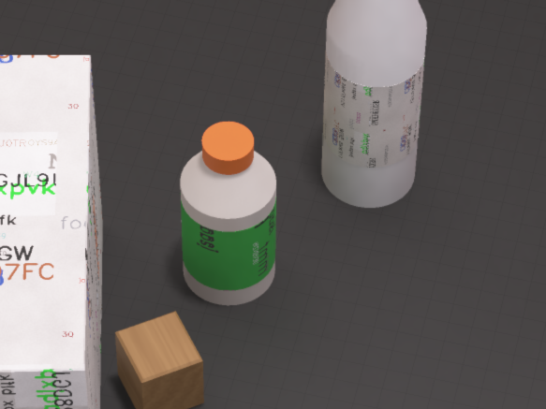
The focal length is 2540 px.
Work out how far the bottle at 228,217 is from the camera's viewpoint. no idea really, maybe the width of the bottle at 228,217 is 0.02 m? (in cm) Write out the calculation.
Real span ~ 5.6 cm
Opposite edges: (181, 213), (275, 213)
Span in pixels = 275 - 181 = 94 px
Depth = focal length * real span / span in pixels = 2540 * 5.6 / 94 = 151.3 cm
